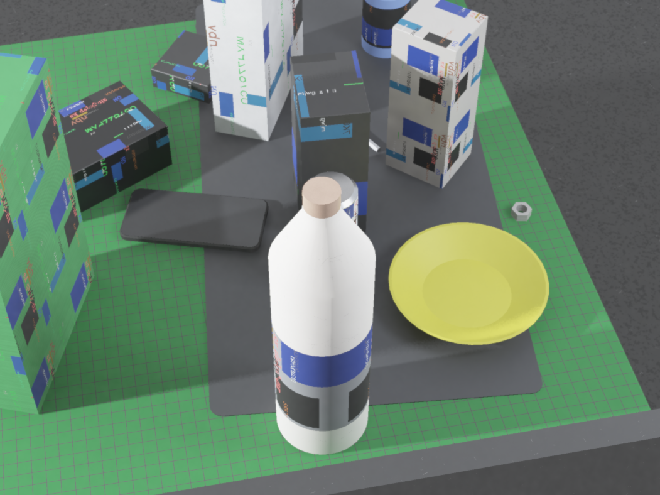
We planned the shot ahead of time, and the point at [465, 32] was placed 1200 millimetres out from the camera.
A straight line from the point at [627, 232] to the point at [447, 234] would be 913 millimetres long.
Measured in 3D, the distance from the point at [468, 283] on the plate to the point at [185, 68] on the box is 435 millimetres.
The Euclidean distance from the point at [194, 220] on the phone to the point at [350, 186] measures 213 millimetres.
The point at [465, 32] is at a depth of 1200 millimetres.
